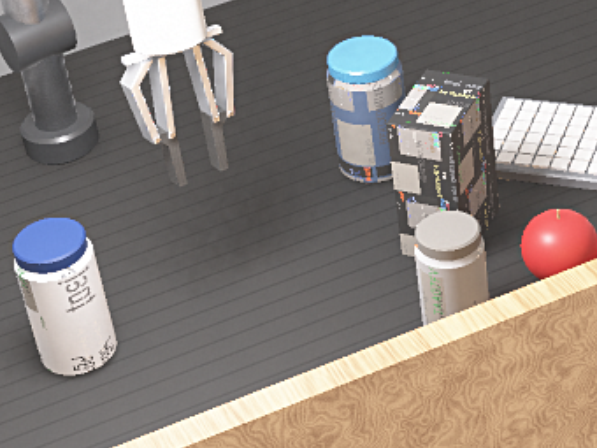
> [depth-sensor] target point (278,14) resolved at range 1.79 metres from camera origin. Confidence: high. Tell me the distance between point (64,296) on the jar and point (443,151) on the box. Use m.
0.32 metres
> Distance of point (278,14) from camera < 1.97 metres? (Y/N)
Y
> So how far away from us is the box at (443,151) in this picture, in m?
1.35 metres
